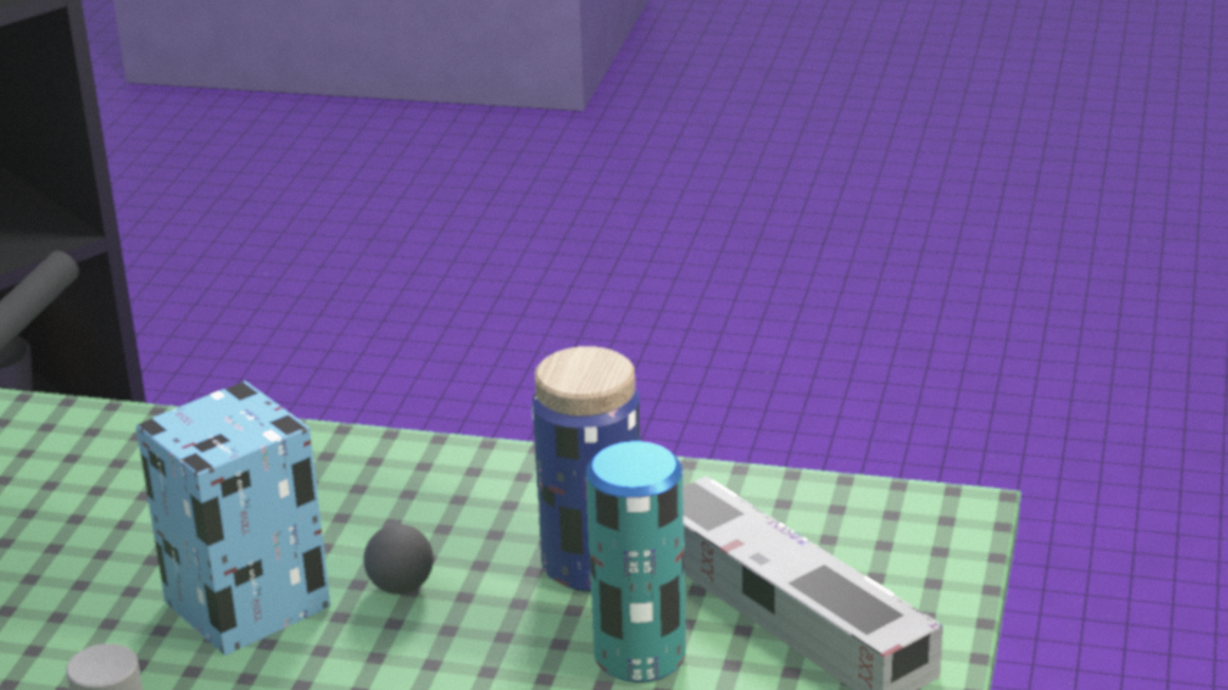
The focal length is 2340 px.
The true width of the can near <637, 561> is 0.05 meters.
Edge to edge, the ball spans 0.04 meters.
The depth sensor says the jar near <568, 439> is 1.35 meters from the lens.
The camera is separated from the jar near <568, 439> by 1.35 meters.
